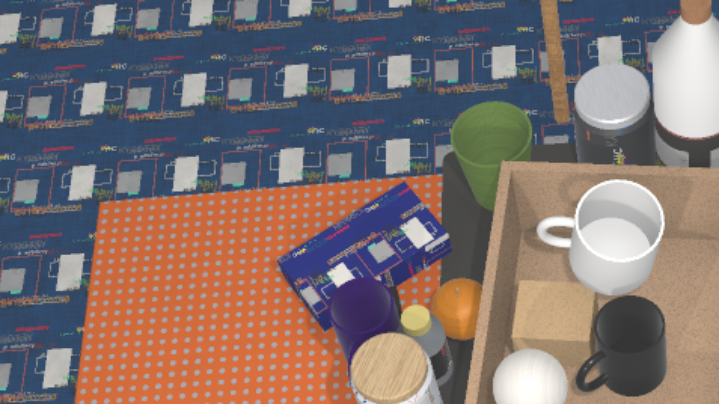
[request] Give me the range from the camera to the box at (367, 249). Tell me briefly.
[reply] Maybe 1.8 m.
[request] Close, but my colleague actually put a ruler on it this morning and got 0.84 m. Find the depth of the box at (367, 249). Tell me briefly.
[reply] 0.84 m, as you mentioned.
